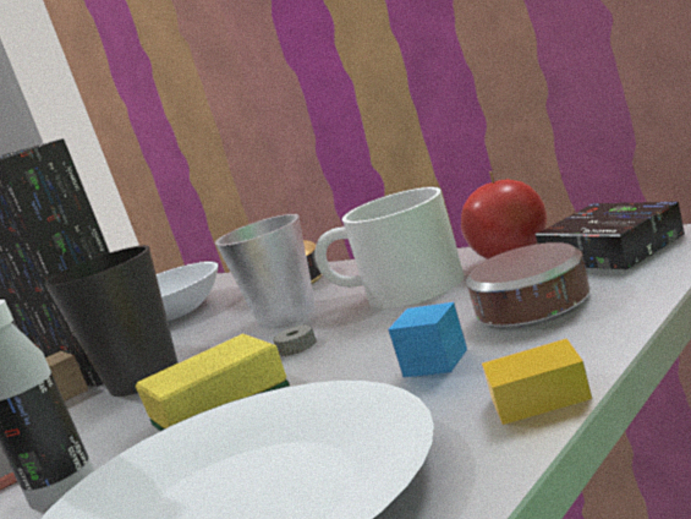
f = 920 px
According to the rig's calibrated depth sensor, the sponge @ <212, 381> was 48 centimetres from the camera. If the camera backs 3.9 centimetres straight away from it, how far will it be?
51.9 centimetres
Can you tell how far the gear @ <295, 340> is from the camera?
55.3 centimetres
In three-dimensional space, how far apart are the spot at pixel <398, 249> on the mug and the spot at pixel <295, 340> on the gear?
8.5 centimetres
